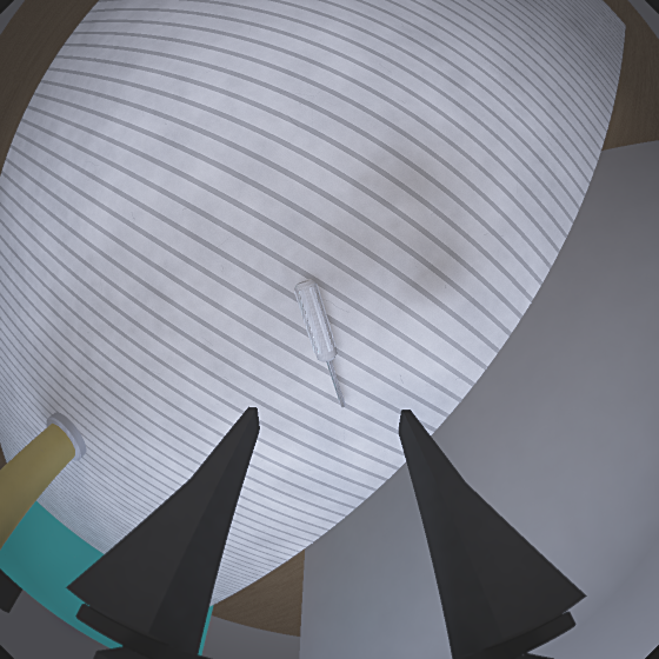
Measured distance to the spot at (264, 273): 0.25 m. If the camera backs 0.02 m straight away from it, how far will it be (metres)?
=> 0.27 m
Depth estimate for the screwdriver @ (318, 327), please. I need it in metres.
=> approx. 0.24 m
